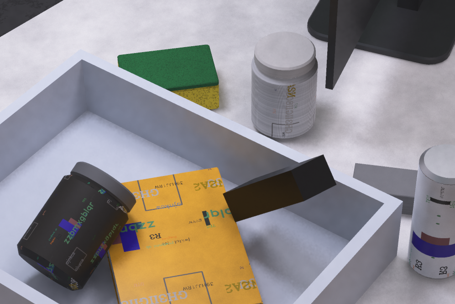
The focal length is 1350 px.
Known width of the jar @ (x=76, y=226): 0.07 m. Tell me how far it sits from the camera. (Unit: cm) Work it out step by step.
Actual size = 7.0 cm (from the question)
Endpoints: (45, 203), (109, 247)
Size in pixels = √((109 − 45)² + (247 − 203)²) = 78 px
Depth = focal length × actual size ÷ size in pixels = 1350 × 7.0 ÷ 78 = 121.2 cm
